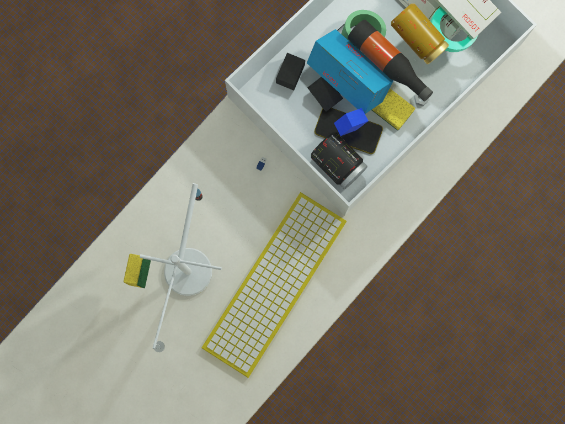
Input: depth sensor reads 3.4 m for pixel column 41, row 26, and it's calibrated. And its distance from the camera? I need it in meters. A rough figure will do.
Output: 3.4 m
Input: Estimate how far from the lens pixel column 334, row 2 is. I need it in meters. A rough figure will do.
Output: 2.8 m
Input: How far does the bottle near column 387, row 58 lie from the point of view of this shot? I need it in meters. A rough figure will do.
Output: 2.6 m
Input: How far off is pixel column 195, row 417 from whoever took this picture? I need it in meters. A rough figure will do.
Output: 2.6 m
